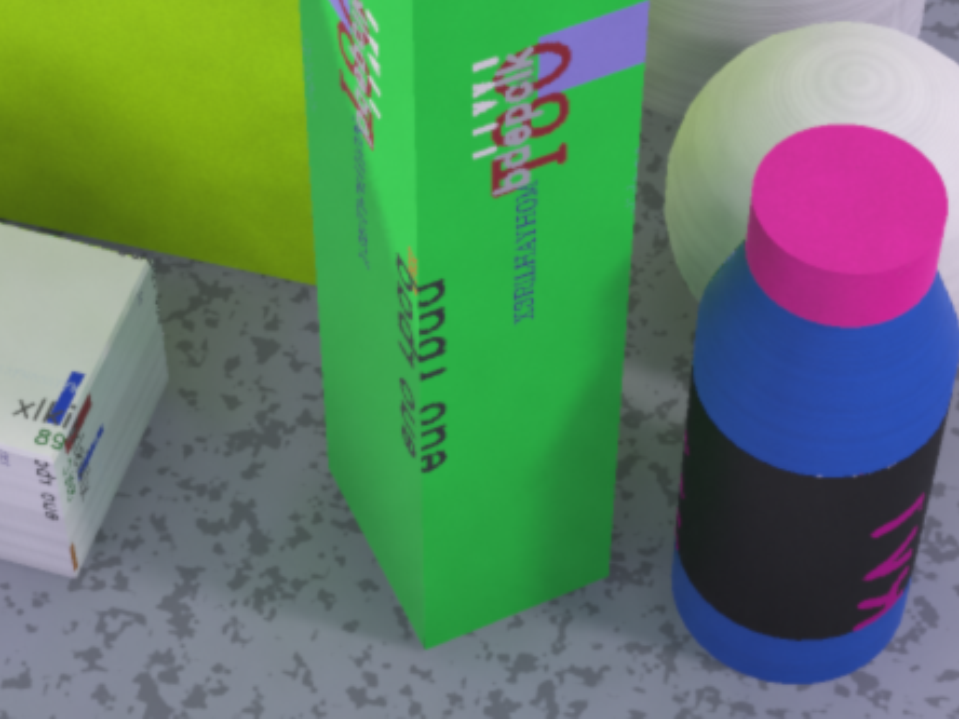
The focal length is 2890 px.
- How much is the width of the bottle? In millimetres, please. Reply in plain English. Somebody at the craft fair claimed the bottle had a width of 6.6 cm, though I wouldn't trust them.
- 41mm, roughly.
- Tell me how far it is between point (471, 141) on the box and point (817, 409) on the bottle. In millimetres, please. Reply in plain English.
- 77mm
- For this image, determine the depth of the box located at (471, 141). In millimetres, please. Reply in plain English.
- It's roughly 414mm from the lens.
